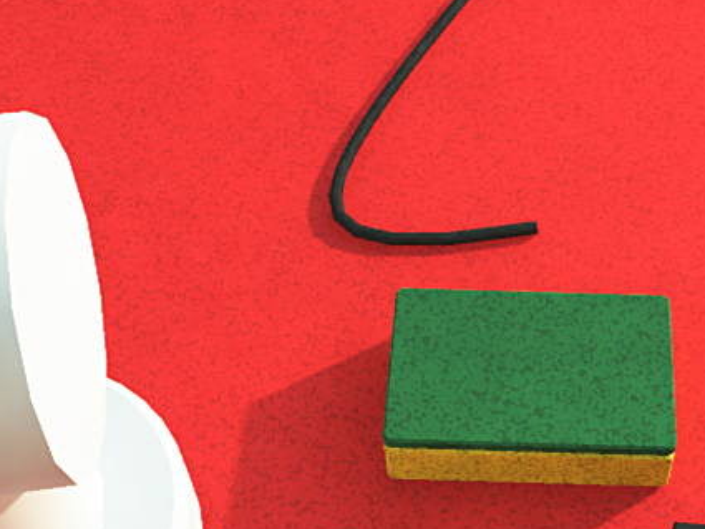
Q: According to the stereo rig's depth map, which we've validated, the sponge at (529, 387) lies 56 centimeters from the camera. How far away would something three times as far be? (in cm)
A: 168 centimeters
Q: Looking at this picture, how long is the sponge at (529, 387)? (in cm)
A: about 11.9 centimeters
